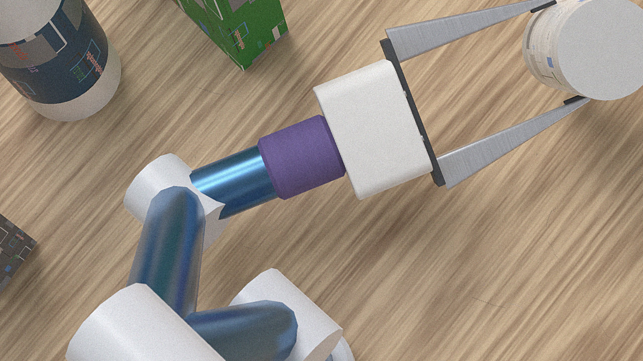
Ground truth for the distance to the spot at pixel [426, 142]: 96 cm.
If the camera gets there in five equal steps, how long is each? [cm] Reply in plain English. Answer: That would be 19.2 cm.
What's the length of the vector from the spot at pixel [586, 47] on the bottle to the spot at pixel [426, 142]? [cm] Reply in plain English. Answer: Straight line: 15.8 cm.
